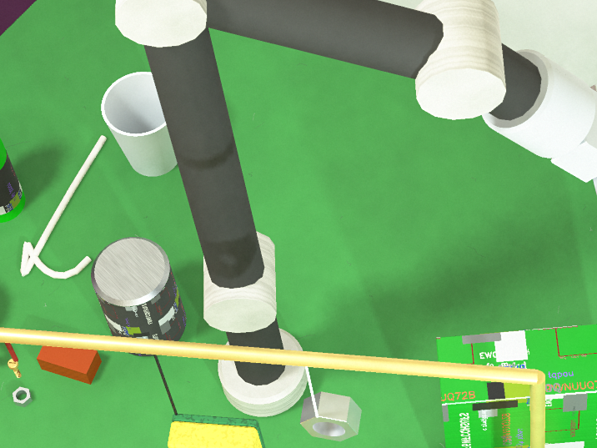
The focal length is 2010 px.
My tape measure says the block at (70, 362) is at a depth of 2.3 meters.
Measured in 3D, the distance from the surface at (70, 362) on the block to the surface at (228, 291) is 0.33 meters.
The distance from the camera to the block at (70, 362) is 2.3 meters.
